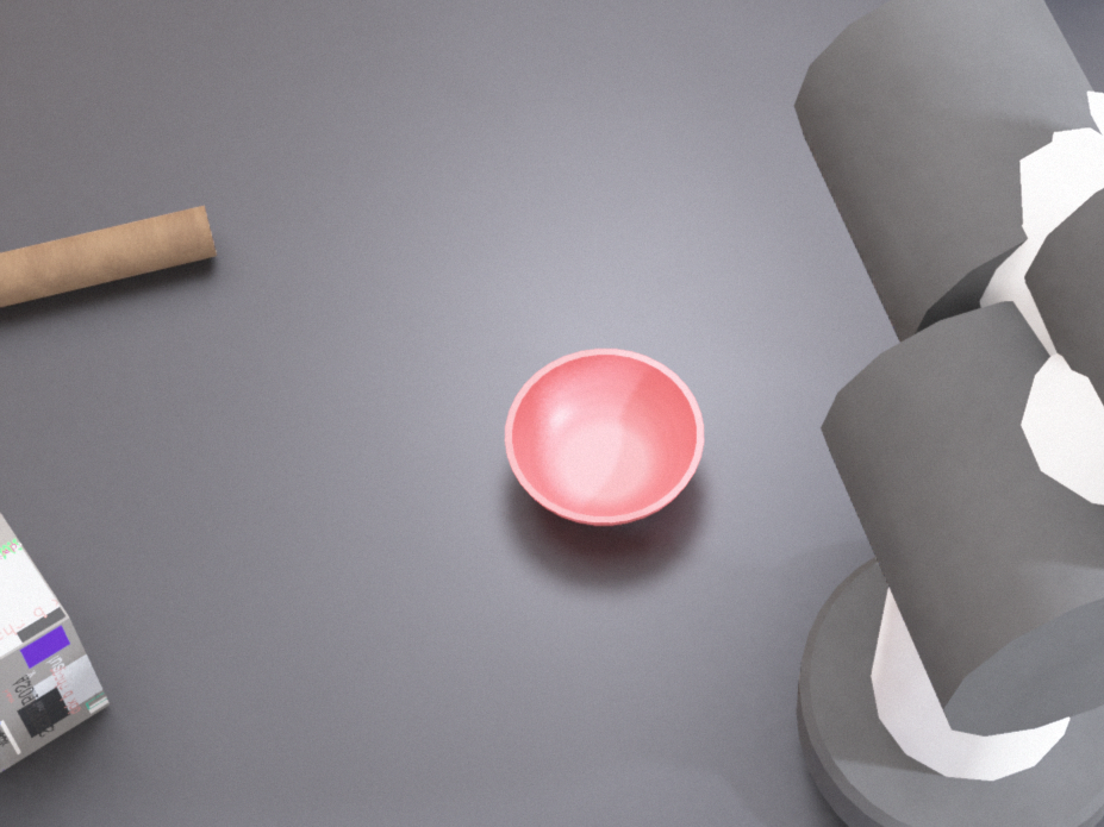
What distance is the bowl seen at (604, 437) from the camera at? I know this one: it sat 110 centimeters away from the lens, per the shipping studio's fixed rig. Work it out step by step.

Depth ≈ 110.0 cm (as stated)
No estimate is needed, so the answer is 110.0 cm.
